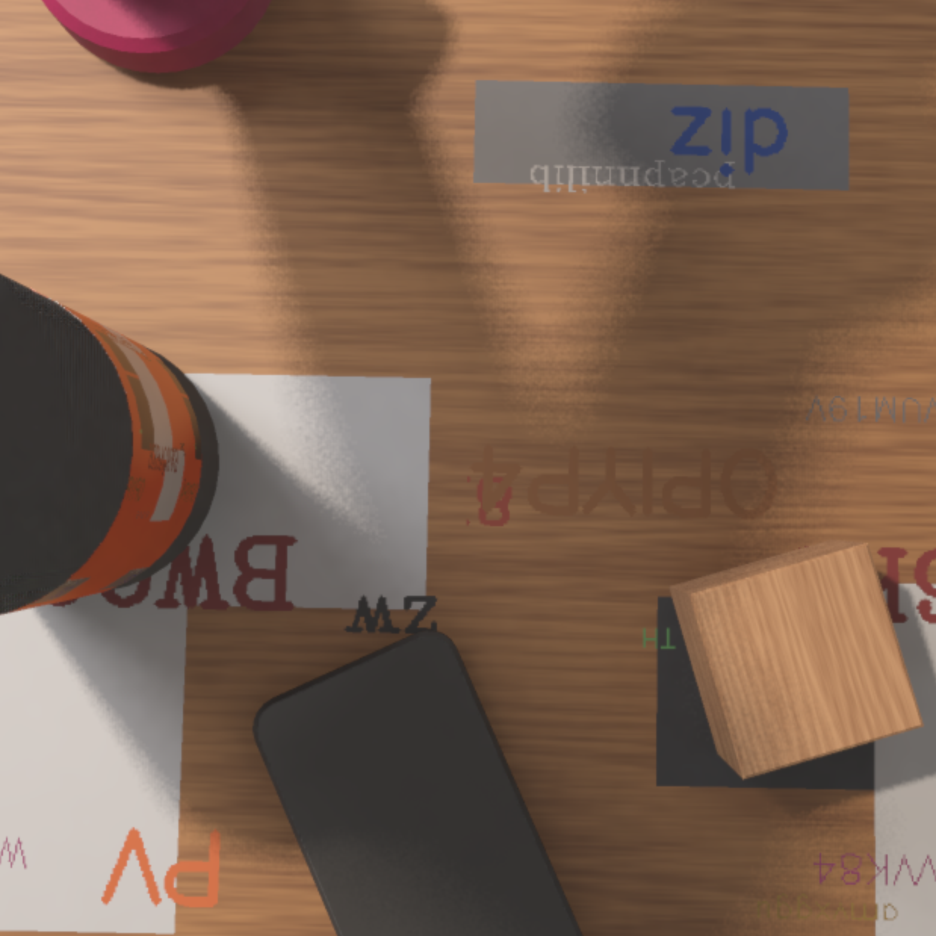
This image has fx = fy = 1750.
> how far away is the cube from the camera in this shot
Around 539 mm.
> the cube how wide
I'd say 63 mm.
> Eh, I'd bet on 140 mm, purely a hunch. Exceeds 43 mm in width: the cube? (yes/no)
Yes
